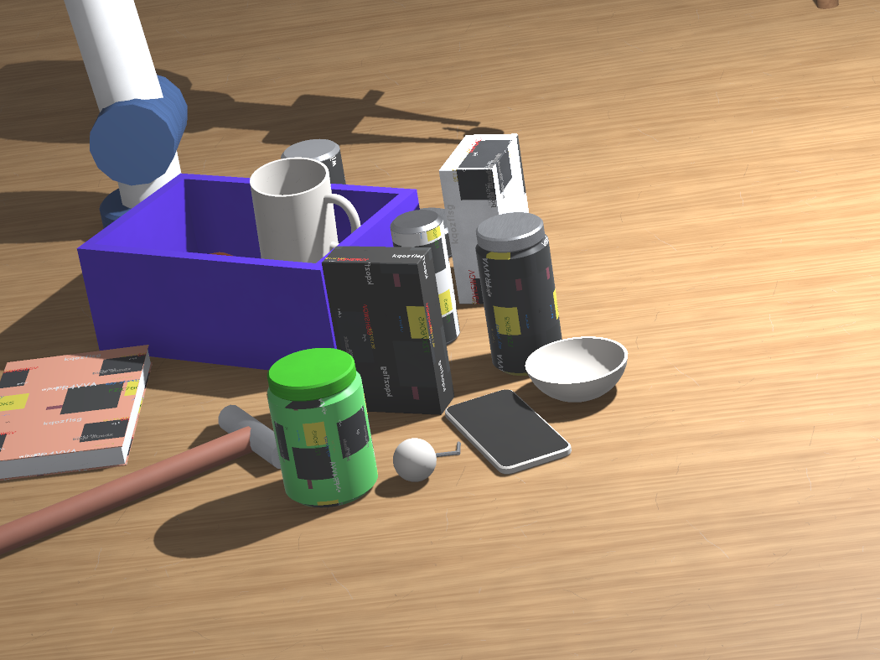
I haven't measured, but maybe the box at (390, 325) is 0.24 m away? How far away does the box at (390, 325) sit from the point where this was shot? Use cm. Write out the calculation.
True size ~ 10.6 cm
Opposite edges: (335, 338), (442, 321)
Size in pixels = sqrt((442 - 335)**2 + (338 - 321)**2) = 108 px
Focal length ~ 2520 px
Depth = focal length * true size / size in pixels = 2520 * 10.6 / 108 = 247.3 cm
